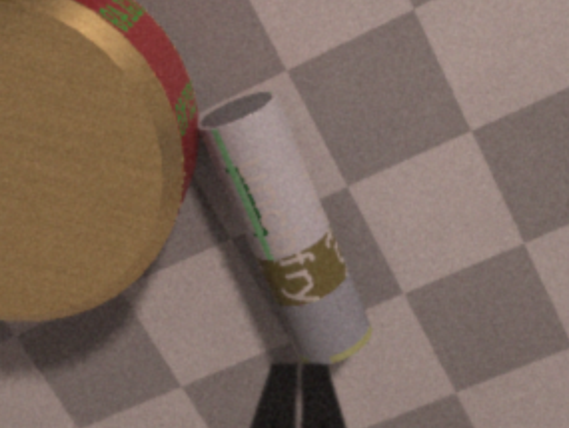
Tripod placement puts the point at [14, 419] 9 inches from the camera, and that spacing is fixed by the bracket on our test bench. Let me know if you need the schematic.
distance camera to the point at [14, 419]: 9 inches
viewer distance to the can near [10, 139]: 7 inches
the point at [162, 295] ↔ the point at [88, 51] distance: 3 inches
